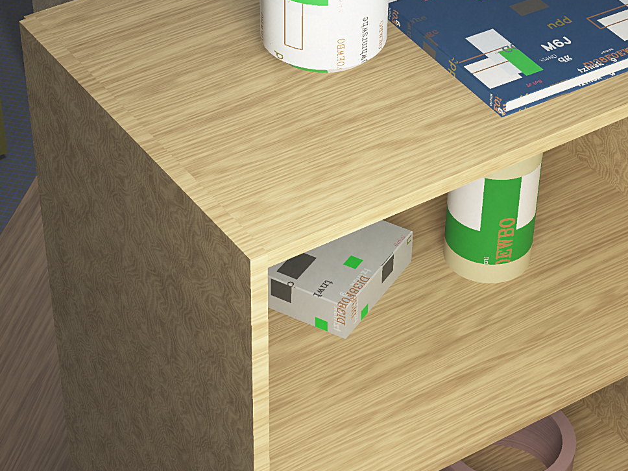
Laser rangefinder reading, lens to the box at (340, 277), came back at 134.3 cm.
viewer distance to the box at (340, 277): 134.3 cm
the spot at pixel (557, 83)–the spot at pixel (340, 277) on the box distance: 28.6 cm
